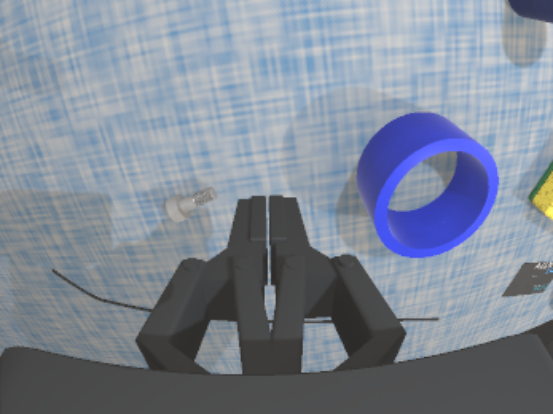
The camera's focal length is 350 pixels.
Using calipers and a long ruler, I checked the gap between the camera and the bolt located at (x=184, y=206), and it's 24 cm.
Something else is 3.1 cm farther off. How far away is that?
27.1 cm
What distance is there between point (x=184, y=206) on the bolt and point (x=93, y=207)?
8.3 cm
